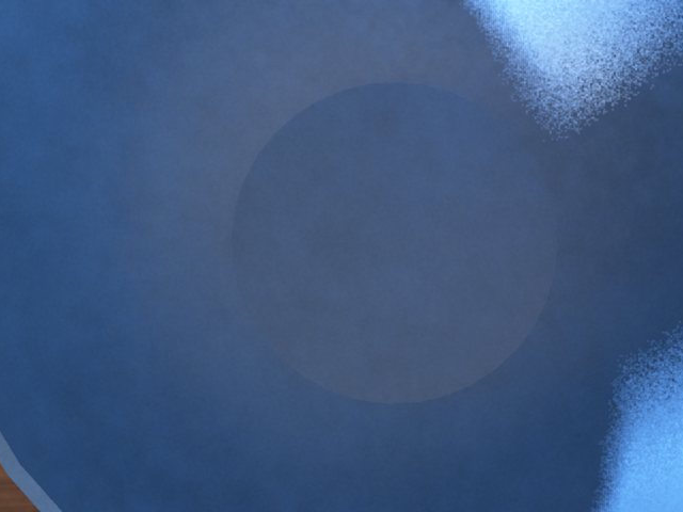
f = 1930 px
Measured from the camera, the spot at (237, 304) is 17.3 in away.
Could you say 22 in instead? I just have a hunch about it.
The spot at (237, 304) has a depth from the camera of 17.3 in.
